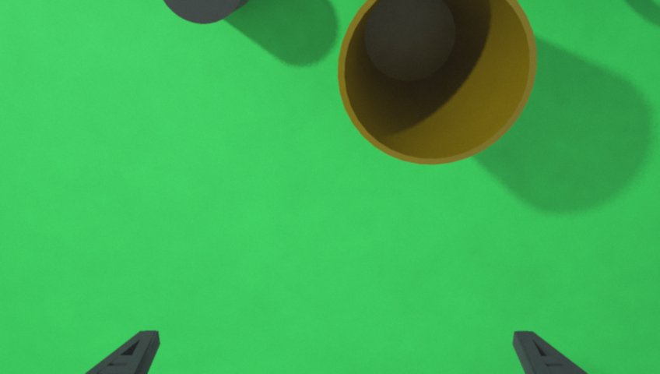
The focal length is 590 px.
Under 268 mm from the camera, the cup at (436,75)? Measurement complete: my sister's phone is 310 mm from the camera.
No.
